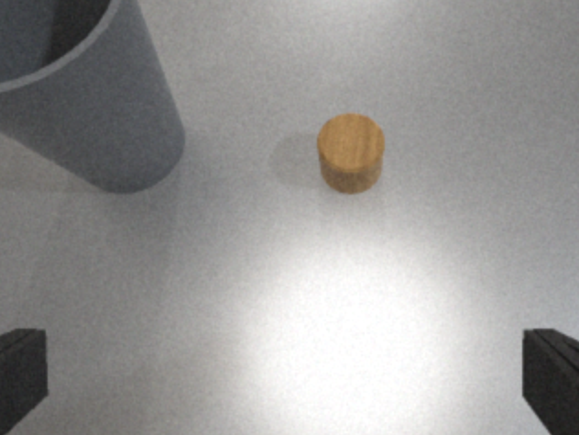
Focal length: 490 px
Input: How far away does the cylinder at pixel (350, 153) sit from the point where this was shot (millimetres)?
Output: 190 millimeters.
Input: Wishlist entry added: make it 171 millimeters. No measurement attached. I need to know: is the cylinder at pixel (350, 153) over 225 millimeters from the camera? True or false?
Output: False.
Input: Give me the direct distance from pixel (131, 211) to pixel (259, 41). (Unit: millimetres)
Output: 104 millimeters.
